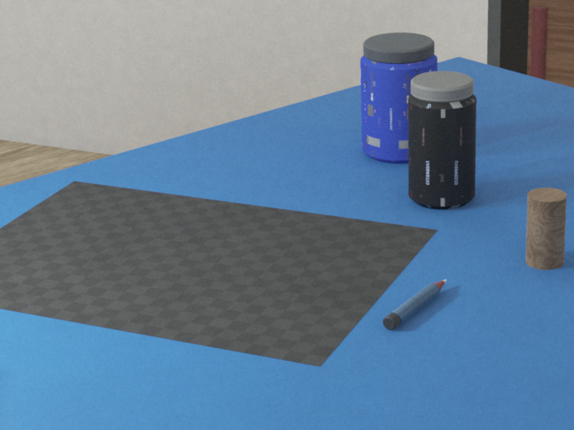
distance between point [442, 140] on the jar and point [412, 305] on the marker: 9.7 inches
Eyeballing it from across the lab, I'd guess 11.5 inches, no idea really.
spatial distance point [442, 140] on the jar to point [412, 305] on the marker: 9.7 inches
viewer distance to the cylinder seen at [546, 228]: 50.2 inches
